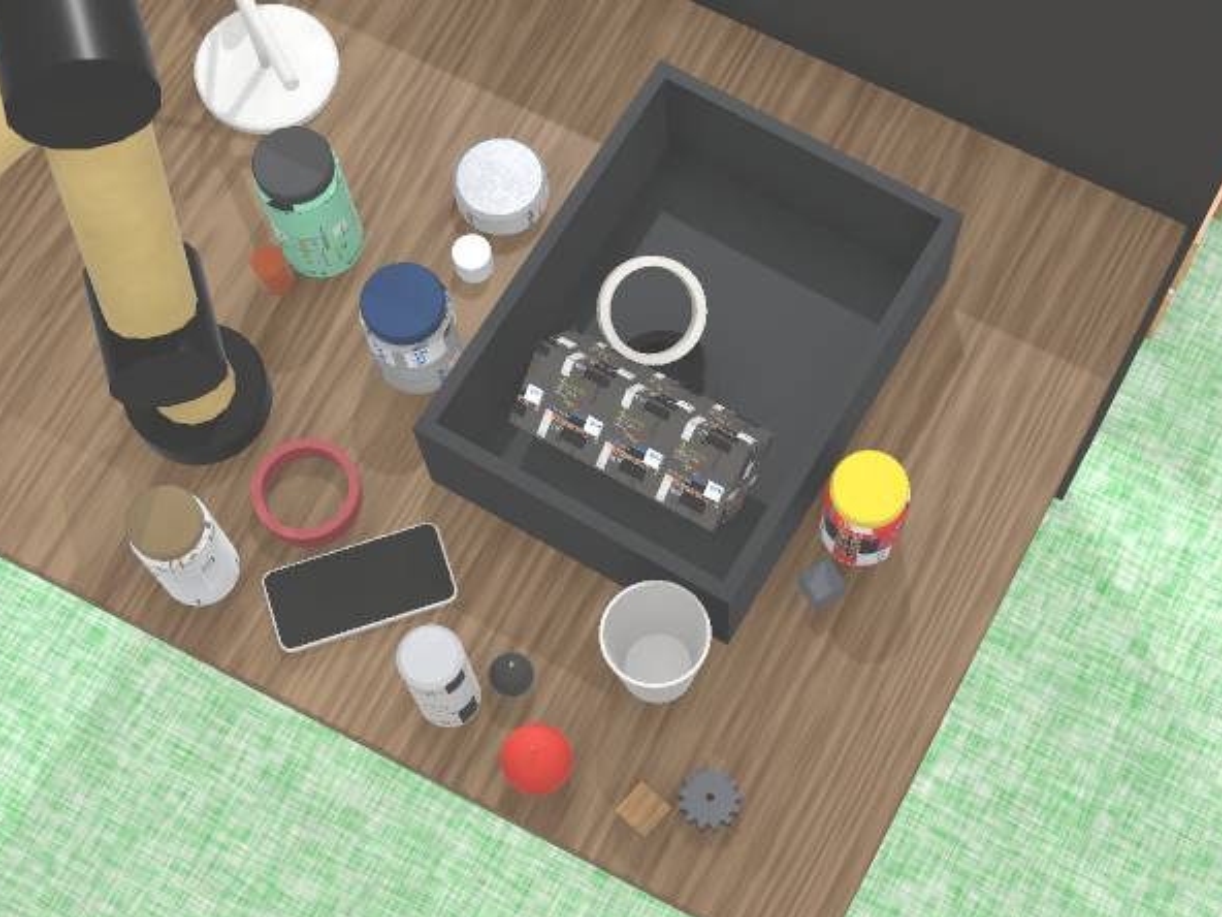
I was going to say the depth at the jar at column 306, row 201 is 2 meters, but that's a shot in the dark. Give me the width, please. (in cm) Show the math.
Depth ≈ 166.6 cm
Opposite edges: (269, 217), (345, 186)
Span in the image = √((345 - 269)² + (217 - 186)²) = 82 px
Focal length ≈ 1960 px
Actual span = depth · span in the image / focal length = 166.6 · 82 / 1960 = 7.0 cm
